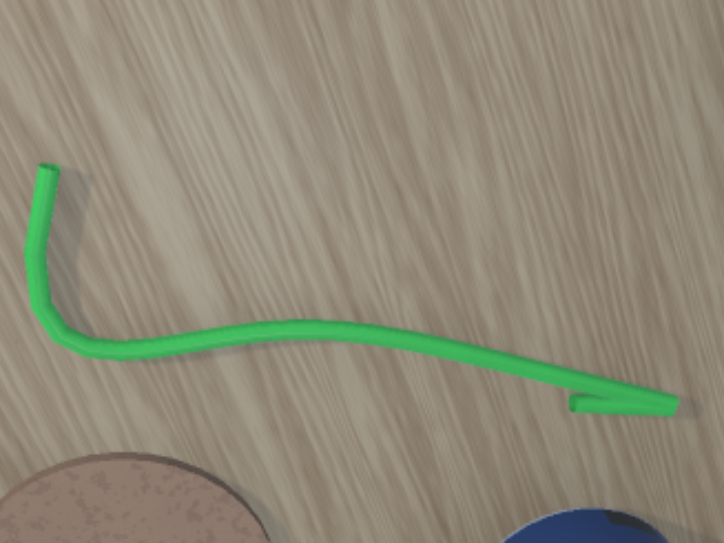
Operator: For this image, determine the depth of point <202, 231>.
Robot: It's about 29.7 cm away.
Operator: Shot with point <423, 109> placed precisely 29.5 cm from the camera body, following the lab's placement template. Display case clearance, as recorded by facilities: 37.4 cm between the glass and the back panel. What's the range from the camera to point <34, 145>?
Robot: That's 27.9 cm.
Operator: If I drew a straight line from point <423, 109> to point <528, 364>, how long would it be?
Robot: 7.8 cm
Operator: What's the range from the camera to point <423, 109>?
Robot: 29.5 cm, going by the figure you gave.
